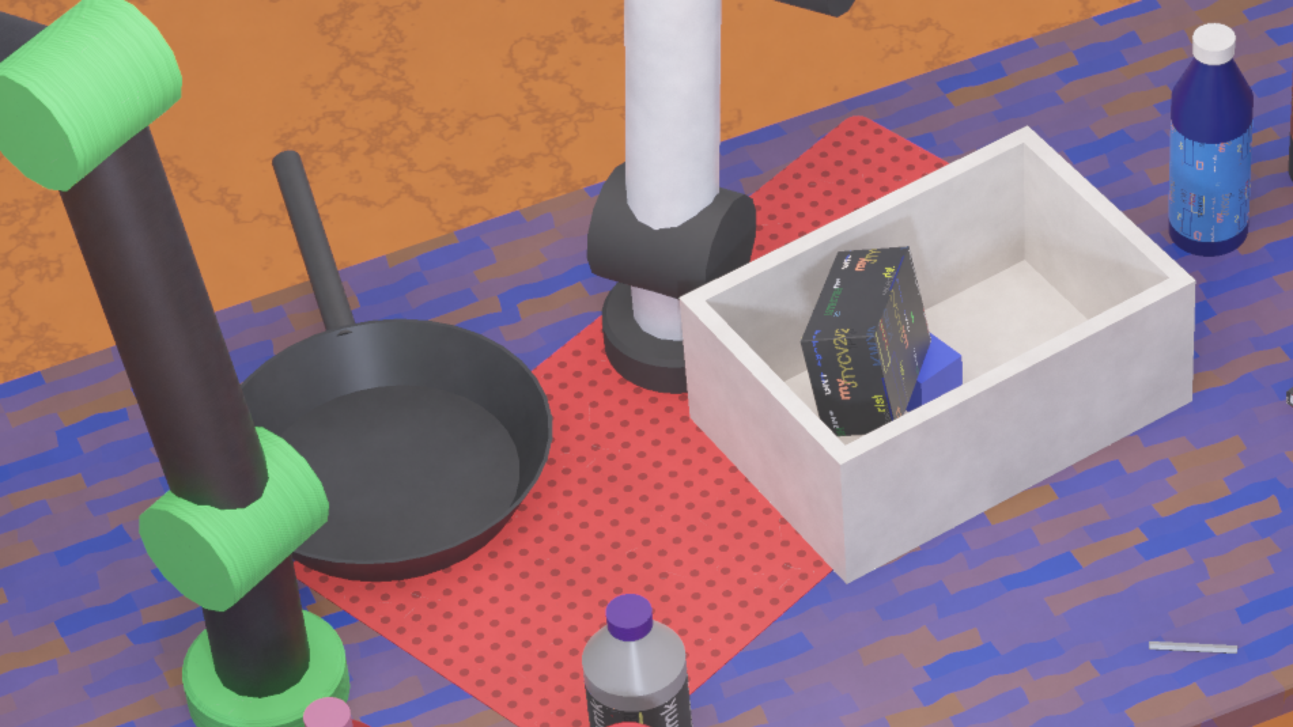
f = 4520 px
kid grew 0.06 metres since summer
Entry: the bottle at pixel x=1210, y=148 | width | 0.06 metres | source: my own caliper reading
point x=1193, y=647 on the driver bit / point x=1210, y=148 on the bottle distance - 0.42 metres.
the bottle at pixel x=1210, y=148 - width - 0.06 metres.
